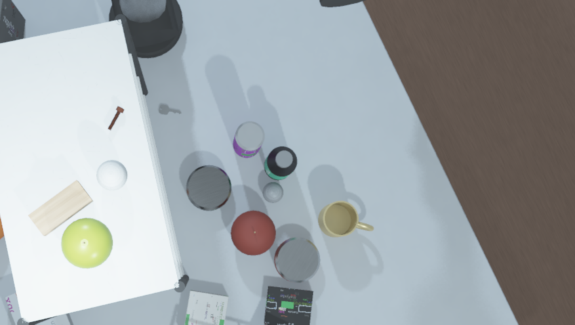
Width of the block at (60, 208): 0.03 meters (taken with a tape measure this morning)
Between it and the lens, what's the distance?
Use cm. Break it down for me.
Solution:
Physical span = 3.0 cm (your figure)
Edges: (52, 197), (68, 218)
Span in the image = sqrt((68 - 52)^2 + (218 - 197)^2) = 26 px
Focal length ≈ 960 px
Distance from the camera = focal length * physical span / span in the image = 960 * 3.0 / 26 = 110.8 cm
